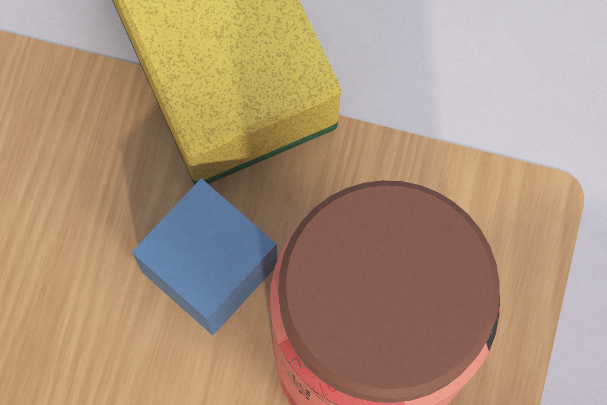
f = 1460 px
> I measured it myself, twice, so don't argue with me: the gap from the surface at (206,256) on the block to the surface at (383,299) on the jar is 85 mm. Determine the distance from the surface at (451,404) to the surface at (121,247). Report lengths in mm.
I get 99 mm.
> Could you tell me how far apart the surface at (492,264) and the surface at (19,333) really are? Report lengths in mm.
150 mm
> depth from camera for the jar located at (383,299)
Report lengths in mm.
It's 299 mm away.
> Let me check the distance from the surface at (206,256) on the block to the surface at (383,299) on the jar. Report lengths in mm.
Based on your figure, 85 mm.
